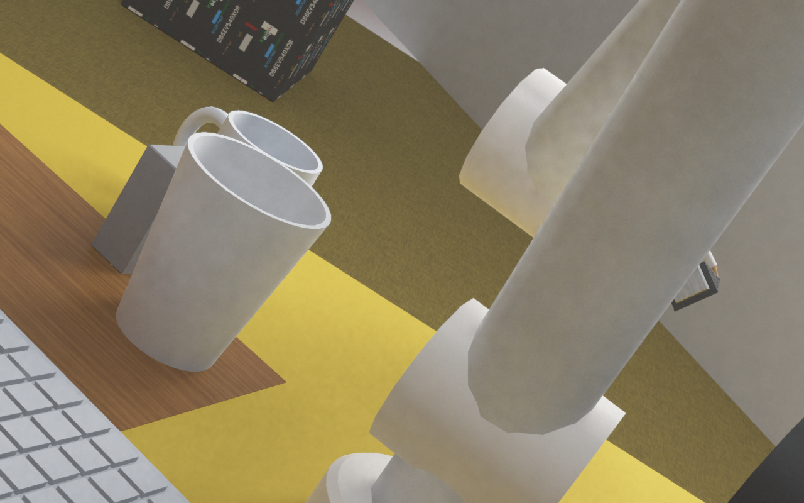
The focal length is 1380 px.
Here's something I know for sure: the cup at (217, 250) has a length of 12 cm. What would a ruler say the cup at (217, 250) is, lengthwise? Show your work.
True size ≈ 12.0 cm (your figure)
No estimate is needed, so the answer is 12.0 cm.
